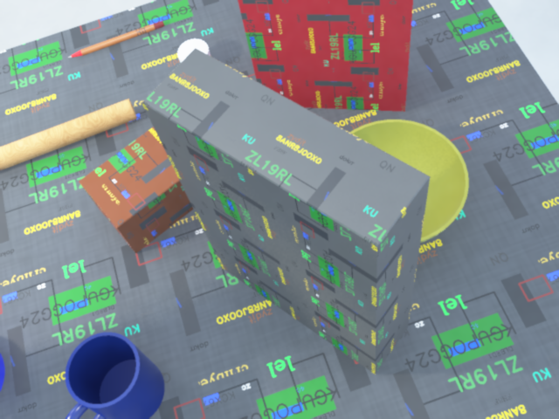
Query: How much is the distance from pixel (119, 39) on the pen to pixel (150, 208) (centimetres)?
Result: 28.7 cm.
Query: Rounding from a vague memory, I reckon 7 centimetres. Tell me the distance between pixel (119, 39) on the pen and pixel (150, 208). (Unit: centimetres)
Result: 28.7 cm.
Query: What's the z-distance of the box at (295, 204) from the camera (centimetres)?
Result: 41.8 cm.
